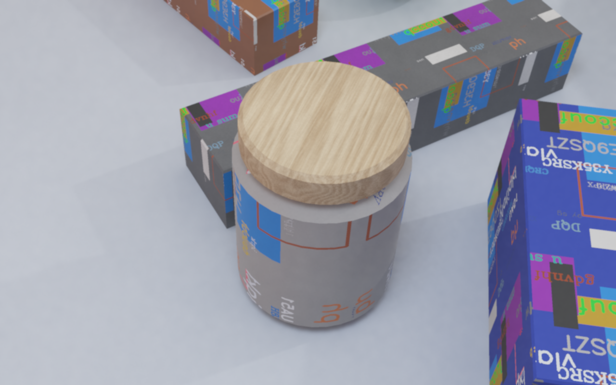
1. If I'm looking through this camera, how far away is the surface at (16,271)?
The surface at (16,271) sits 35.6 cm from the camera.
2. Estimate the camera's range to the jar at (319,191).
The jar at (319,191) sits 27.4 cm from the camera.
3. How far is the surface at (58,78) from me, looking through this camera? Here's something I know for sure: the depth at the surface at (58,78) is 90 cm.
The surface at (58,78) sits 90 cm from the camera.
